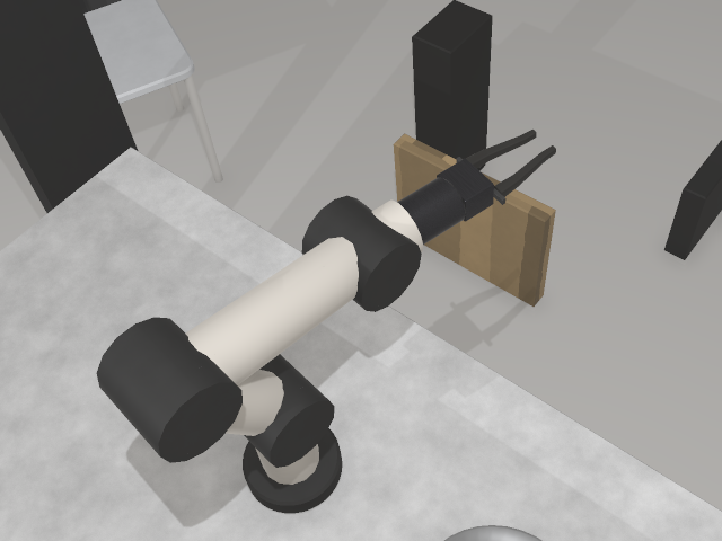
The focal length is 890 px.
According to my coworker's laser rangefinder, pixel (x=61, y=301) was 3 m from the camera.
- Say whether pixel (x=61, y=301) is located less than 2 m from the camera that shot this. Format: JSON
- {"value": false}
